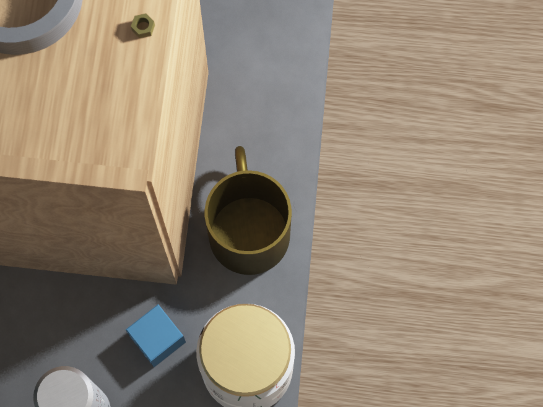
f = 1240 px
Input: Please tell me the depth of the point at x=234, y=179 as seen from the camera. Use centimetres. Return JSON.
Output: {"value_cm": 119.8}
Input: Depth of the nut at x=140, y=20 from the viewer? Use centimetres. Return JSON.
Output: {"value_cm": 96.2}
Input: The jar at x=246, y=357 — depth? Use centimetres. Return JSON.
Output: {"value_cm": 110.8}
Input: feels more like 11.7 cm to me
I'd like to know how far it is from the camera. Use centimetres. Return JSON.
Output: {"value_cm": 110.8}
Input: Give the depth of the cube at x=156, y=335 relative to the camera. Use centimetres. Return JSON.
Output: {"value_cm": 119.5}
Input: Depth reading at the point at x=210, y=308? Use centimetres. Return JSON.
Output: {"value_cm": 124.3}
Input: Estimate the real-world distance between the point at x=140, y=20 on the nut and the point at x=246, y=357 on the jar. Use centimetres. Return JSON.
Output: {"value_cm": 32.7}
